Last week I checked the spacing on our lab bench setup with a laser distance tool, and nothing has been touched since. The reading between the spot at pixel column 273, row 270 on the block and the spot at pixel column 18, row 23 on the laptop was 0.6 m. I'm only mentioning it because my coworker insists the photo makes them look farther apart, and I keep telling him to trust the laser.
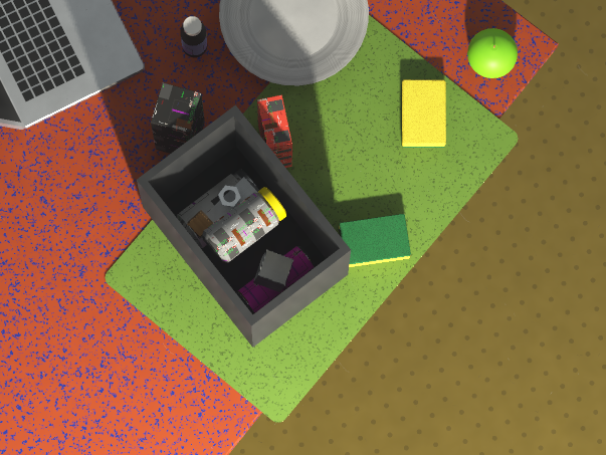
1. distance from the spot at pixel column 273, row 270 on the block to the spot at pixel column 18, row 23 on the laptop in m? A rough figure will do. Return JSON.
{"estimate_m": 0.6}
